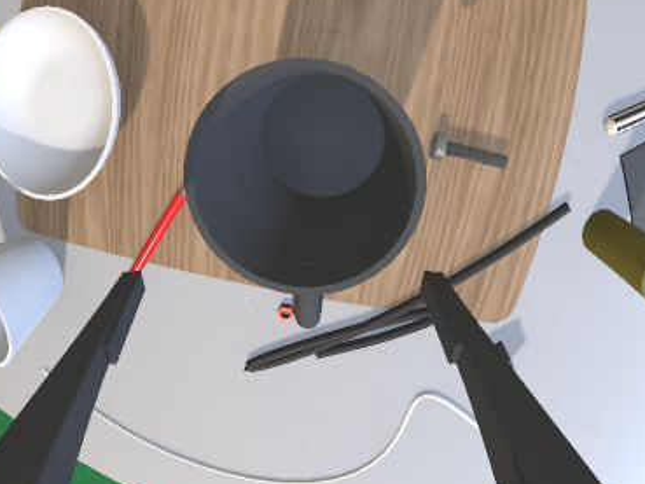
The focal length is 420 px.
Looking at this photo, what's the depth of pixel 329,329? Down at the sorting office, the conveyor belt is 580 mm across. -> 269 mm
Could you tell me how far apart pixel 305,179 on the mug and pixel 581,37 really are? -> 185 mm
